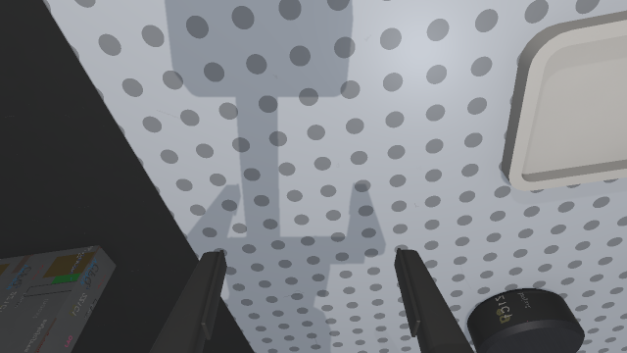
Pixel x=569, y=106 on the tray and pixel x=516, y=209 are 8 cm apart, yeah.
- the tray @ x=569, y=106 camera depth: 19.4 cm
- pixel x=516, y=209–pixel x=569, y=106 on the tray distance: 8 cm
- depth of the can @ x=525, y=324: 27.8 cm
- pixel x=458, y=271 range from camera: 28.8 cm
